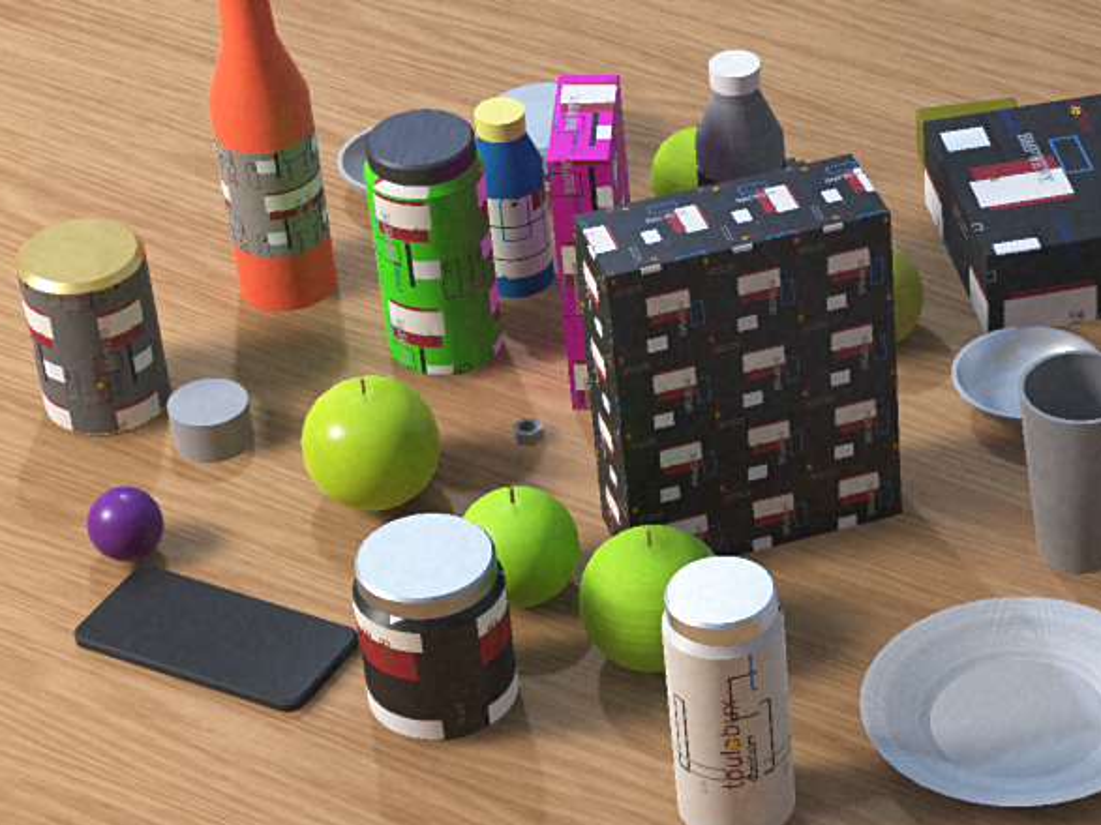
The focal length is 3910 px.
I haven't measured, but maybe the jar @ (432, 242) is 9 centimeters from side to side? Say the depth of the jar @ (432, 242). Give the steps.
Physical size ≈ 6.8 cm
Edge pixels: (375, 250), (490, 234)
Apparent size = √((490 − 375)² + (250 − 234)²) = 116 px
Depth = focal length × physical size / apparent size = 3910 × 6.8 / 116 = 229.2 cm
